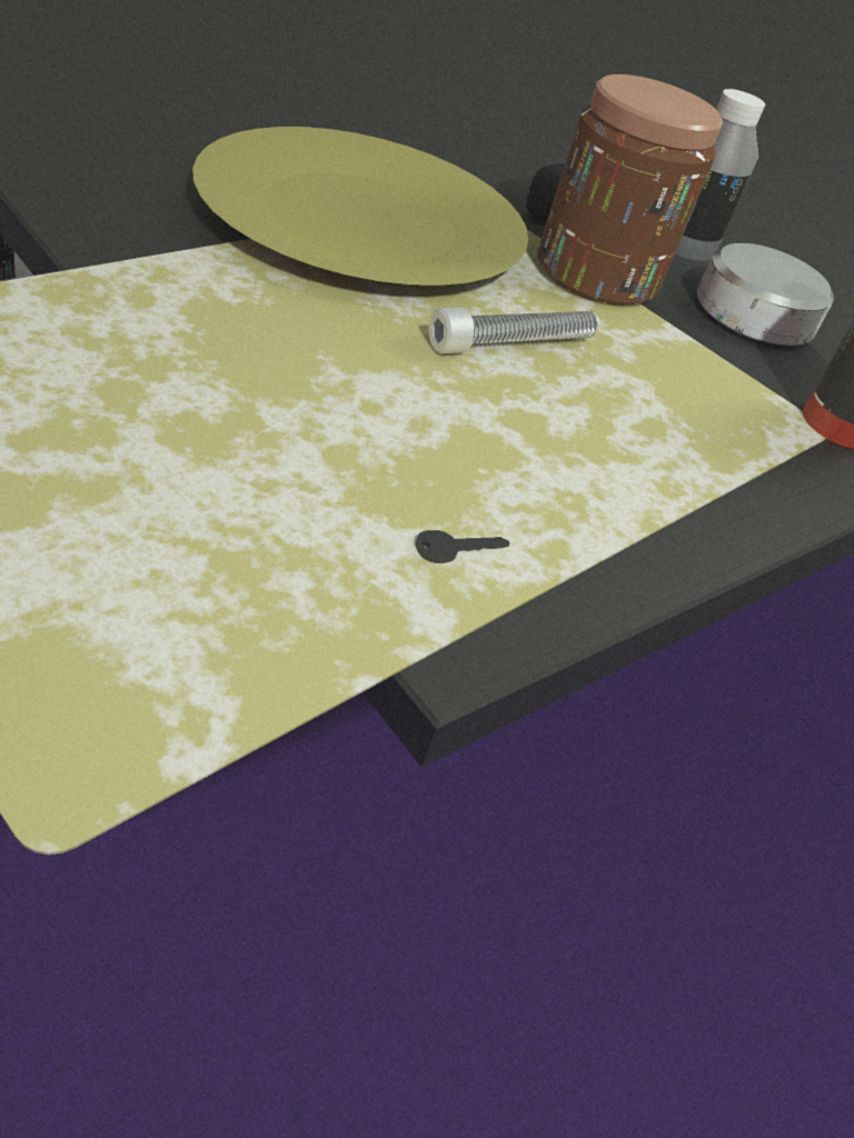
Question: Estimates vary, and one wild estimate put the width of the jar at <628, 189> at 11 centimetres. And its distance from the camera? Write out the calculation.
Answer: Physical span ≈ 8.3 cm
Edges: (563, 170), (691, 212)
Span in pixels = √((691 - 563)² + (212 - 170)²) = 135 px
Focal length ≈ 1010 px
Distance = focal length × physical span / span in pixels = 1010 × 8.3 / 135 = 62.1 cm
